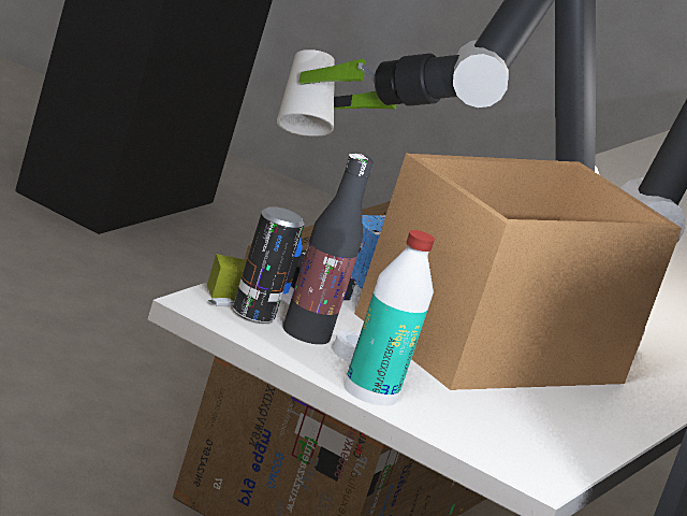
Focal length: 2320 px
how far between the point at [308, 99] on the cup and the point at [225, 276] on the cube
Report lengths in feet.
approximately 1.5 feet
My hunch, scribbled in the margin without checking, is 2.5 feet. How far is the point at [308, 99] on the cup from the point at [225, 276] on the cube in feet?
approximately 1.5 feet
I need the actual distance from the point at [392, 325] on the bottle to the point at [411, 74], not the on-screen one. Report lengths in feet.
approximately 1.9 feet
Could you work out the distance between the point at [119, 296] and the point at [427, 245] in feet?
approximately 7.9 feet
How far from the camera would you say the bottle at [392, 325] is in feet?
approximately 8.6 feet
